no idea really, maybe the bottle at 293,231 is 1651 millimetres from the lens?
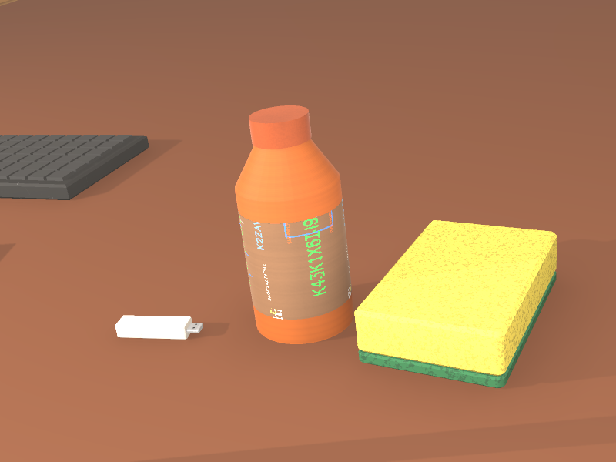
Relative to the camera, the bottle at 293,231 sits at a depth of 397 millimetres.
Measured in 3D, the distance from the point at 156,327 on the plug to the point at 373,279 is 130 millimetres.
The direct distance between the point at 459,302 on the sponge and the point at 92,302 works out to 231 millimetres.
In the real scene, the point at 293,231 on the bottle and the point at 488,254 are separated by 107 millimetres, point to point.
